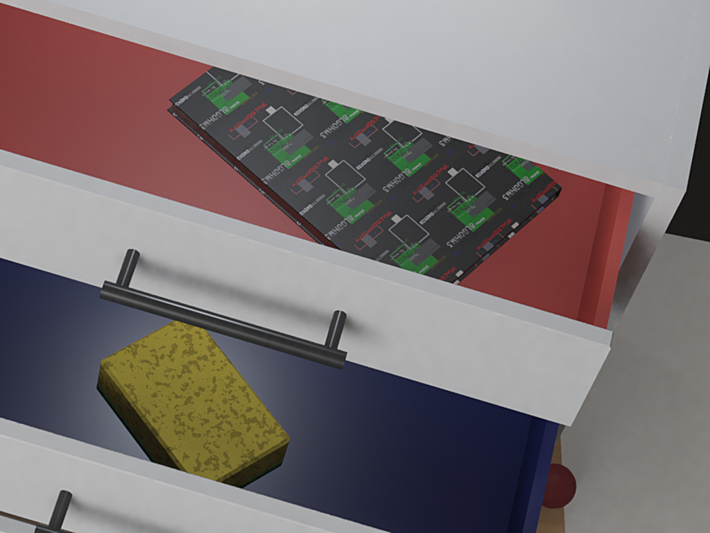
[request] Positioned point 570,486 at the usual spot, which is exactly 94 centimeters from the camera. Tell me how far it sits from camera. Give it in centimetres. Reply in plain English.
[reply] 94 centimeters.
